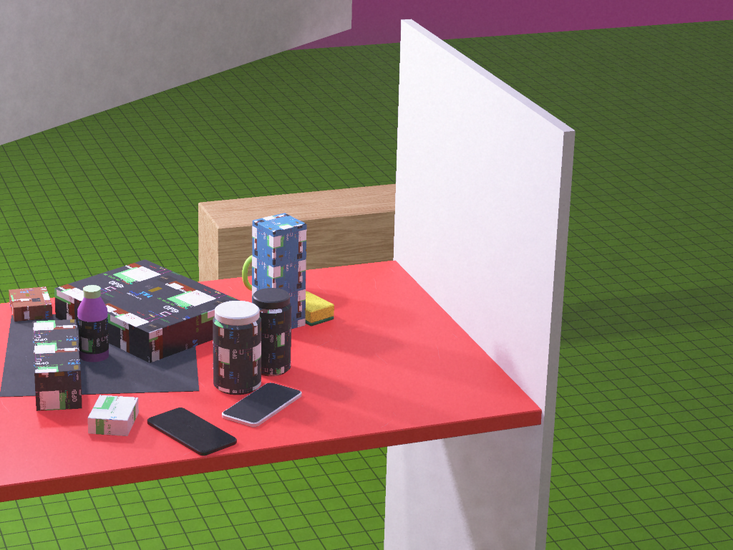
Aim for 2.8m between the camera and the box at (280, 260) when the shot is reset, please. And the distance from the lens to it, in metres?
3.28m.

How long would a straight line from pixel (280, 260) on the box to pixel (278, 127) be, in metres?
3.74m.

